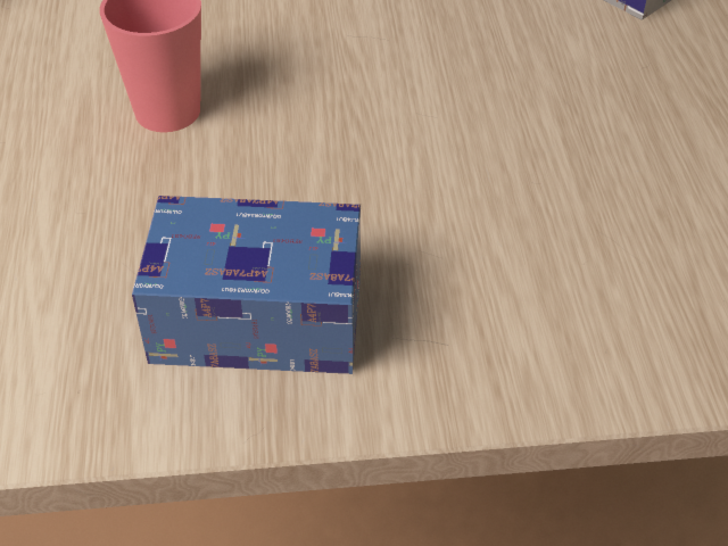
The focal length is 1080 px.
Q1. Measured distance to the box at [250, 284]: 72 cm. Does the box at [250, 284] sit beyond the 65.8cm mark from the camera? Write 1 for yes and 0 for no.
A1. 1

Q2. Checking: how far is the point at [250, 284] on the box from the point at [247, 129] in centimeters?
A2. 26.5

